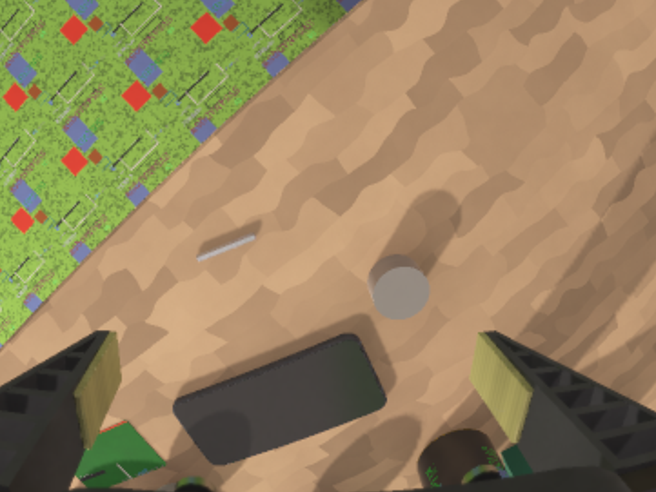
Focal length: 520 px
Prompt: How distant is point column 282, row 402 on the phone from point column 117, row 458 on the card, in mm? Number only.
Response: 152

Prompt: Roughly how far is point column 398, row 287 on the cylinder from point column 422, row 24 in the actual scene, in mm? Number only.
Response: 162

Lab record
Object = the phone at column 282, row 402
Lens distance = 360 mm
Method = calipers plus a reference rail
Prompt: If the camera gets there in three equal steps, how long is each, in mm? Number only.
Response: 120

